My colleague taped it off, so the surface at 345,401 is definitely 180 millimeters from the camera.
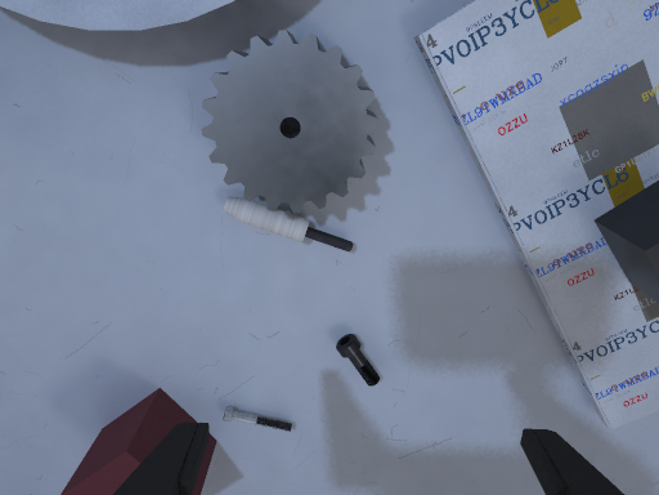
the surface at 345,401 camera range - 180 millimeters
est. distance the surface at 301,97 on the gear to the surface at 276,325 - 81 millimeters
